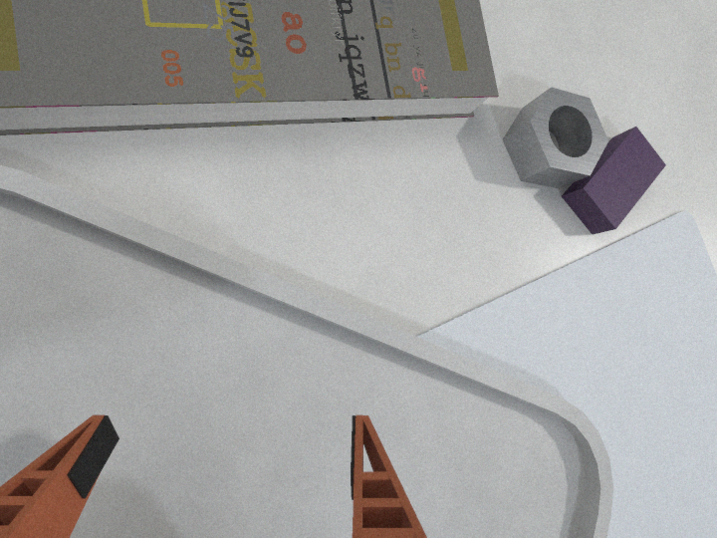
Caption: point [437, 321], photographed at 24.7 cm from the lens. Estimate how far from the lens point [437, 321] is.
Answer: 24.7 cm
